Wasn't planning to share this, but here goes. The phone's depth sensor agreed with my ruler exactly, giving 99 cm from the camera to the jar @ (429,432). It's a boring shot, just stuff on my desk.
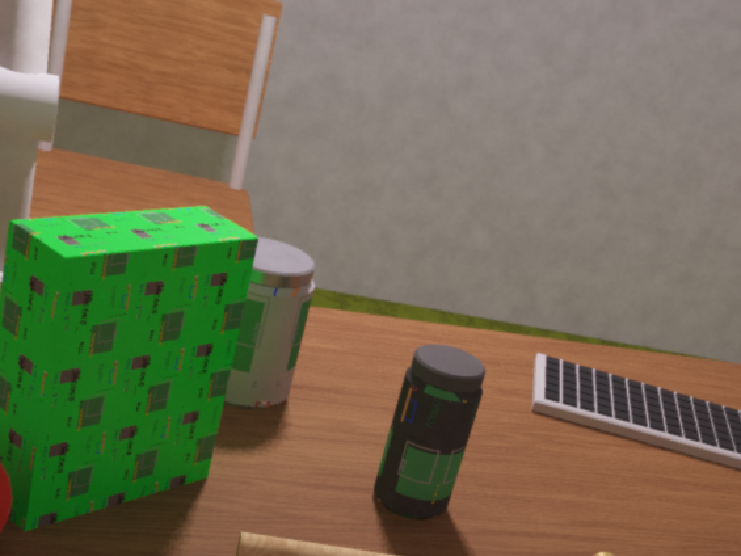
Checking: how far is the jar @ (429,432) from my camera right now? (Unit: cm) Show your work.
Depth ≈ 99.0 cm, as given
There's nothing to calculate: the depth is 99.0 cm.
